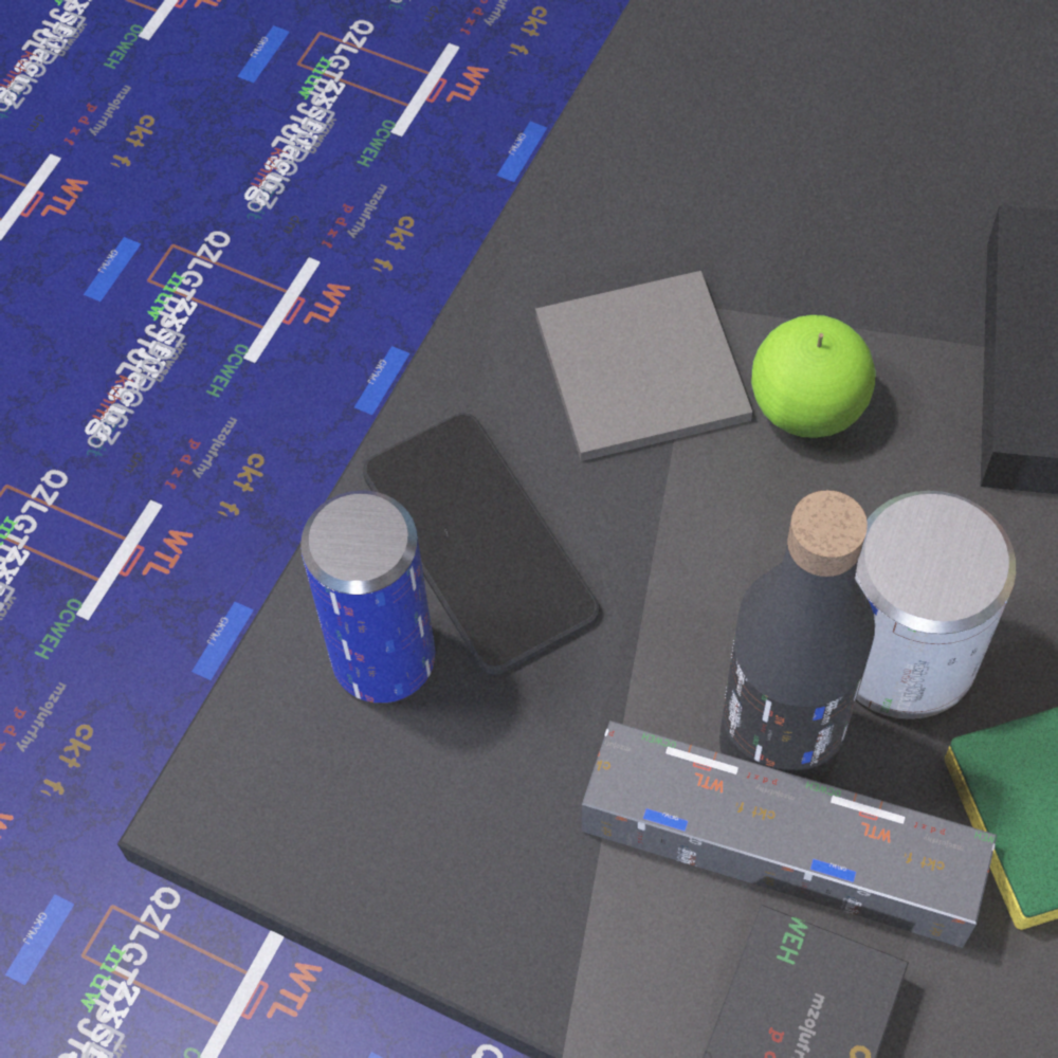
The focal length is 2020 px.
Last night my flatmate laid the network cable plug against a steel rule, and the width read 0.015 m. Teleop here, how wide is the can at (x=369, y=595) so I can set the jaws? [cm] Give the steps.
Distance from the camera ≈ 94.1 cm
Edge pixels: (315, 605), (425, 588)
Size in pixels = √((425 − 315)² + (605 − 588)²) = 111 px
Actual size = distance from the camera × size in pixels / focal length = 94.1 × 111 / 2020 = 5.2 cm
